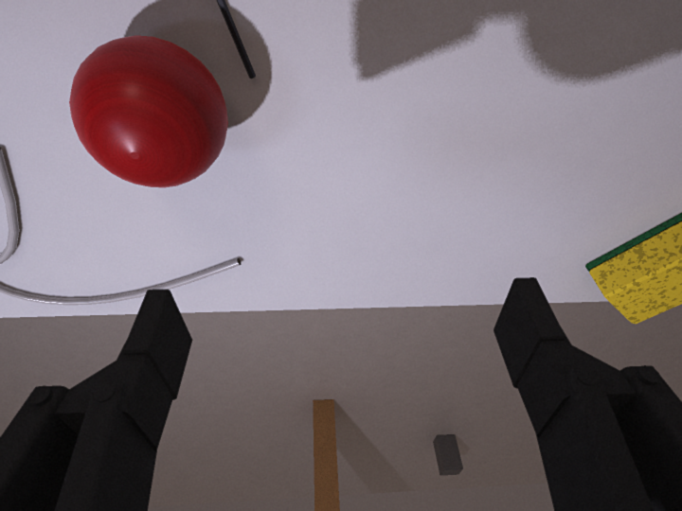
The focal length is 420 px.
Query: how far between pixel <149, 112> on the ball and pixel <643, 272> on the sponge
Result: 0.343 m
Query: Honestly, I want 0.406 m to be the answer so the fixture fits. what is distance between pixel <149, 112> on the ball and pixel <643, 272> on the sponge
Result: 0.343 m
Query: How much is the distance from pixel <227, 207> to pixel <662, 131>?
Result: 0.281 m
